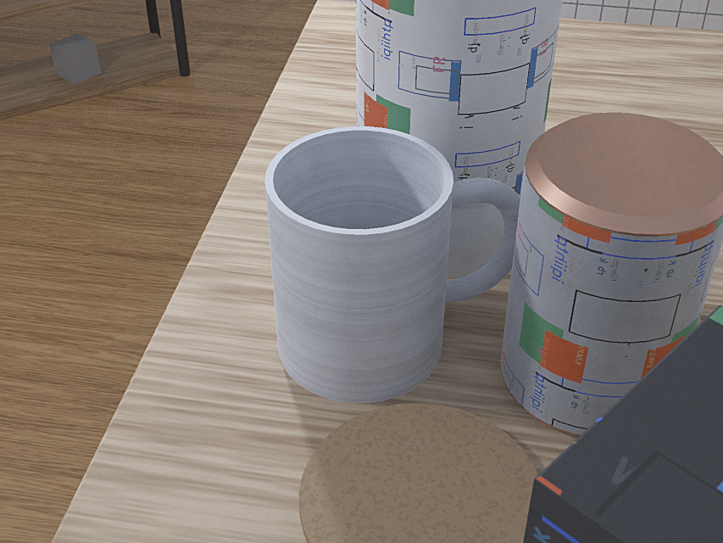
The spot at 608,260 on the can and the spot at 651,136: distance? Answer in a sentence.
A straight line from the spot at 608,260 on the can to the spot at 651,136 would be 5.8 centimetres long.

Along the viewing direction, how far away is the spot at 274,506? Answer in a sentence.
The distance between the lens and the spot at 274,506 is 37.5 centimetres.

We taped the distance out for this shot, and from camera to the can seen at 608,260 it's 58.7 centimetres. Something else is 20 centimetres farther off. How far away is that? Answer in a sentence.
It works out to 78.7 centimetres.

